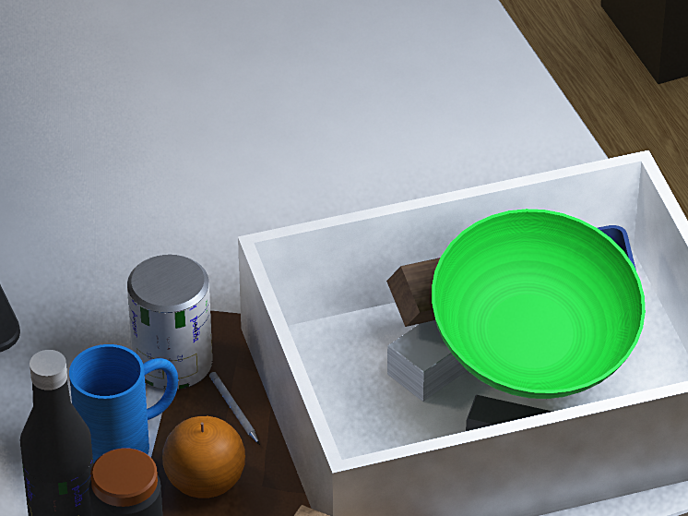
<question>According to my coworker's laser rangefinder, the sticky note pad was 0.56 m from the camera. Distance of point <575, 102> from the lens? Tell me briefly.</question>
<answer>In camera coordinates, point <575, 102> has a depth of 4.22 m.</answer>
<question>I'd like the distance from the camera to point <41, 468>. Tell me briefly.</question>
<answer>The z-distance from the camera to point <41, 468> is 2.61 m.</answer>
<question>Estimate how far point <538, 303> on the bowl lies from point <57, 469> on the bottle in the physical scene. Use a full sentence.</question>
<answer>The straight-line distance between point <57, 469> on the bottle and point <538, 303> on the bowl is 0.48 m.</answer>
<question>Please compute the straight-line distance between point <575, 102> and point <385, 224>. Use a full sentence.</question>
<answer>The direct distance between point <575, 102> and point <385, 224> works out to 1.41 m.</answer>
